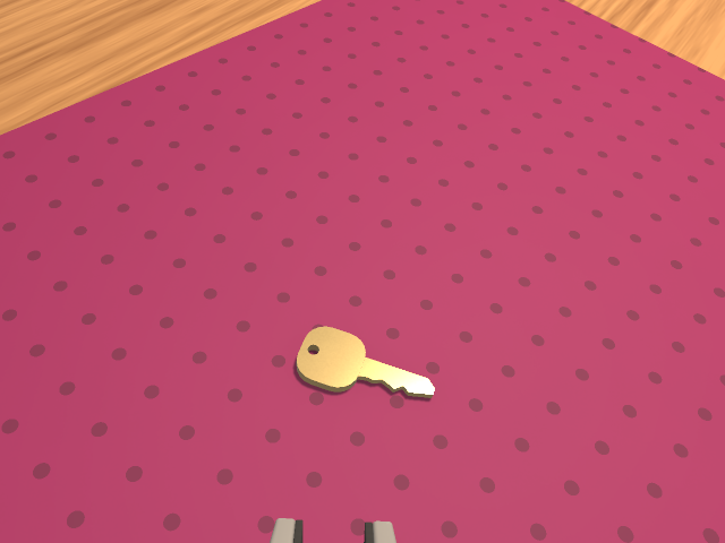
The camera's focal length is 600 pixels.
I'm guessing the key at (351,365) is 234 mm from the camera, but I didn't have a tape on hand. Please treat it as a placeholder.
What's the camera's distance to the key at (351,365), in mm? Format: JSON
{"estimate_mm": 207}
